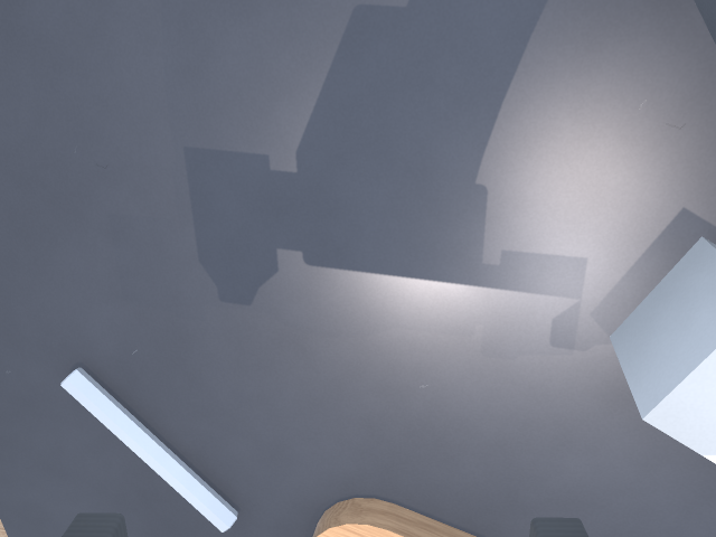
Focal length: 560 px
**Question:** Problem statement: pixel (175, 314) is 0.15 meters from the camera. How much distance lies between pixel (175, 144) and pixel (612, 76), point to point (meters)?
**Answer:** It comes to 0.1 meters.

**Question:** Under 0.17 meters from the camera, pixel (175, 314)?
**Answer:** yes

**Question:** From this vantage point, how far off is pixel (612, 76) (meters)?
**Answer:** The camera is 0.11 meters from pixel (612, 76).

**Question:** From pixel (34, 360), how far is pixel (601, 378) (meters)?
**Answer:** Straight line: 0.16 meters.

